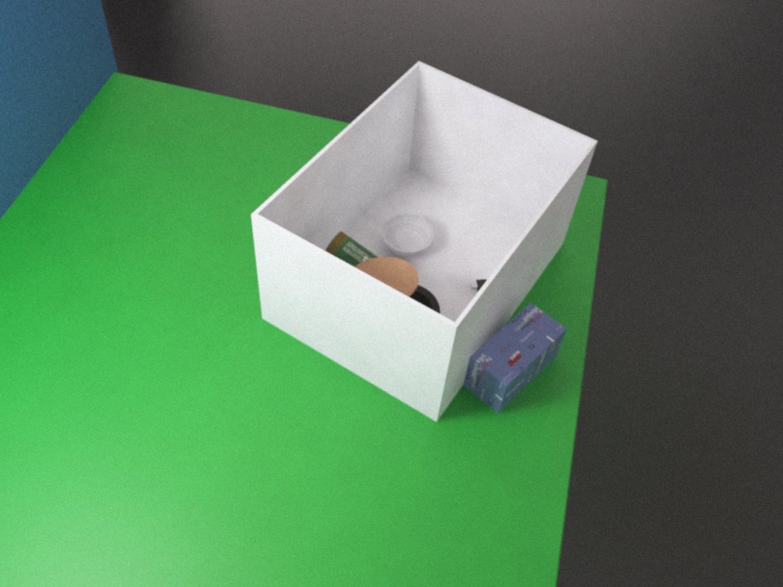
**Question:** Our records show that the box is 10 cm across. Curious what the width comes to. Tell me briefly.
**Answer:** 10 cm

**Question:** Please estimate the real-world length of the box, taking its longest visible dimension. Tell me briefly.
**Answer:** It's 18.1 cm long.

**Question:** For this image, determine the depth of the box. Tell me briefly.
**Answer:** That's 132.5 cm.

